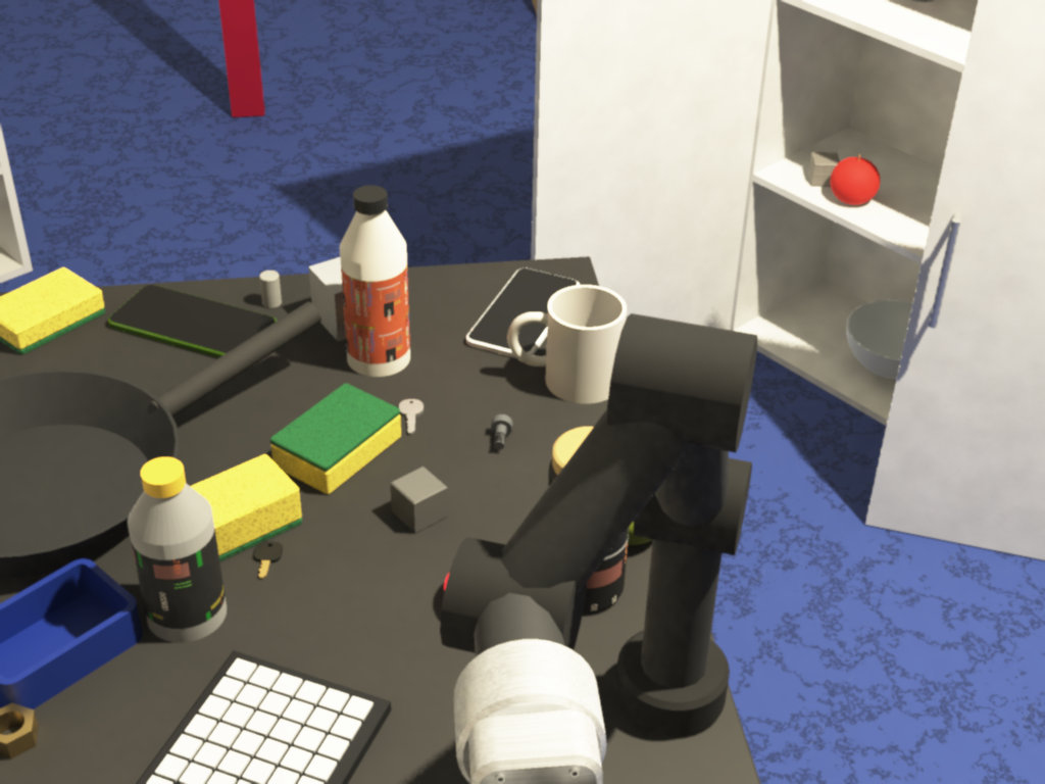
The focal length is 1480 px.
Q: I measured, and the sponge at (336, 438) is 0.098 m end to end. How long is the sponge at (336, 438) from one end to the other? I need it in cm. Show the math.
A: Physical span = 9.8 cm (your figure)
No estimate is needed, so the answer is 9.8 cm.
